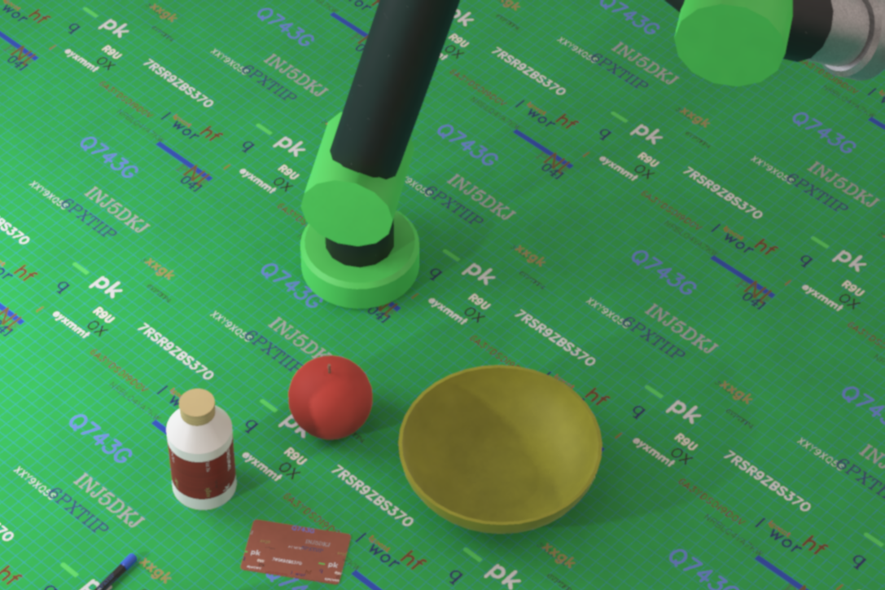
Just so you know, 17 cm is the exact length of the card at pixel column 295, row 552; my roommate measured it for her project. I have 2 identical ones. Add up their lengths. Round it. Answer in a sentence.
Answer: That comes to 34 cm.
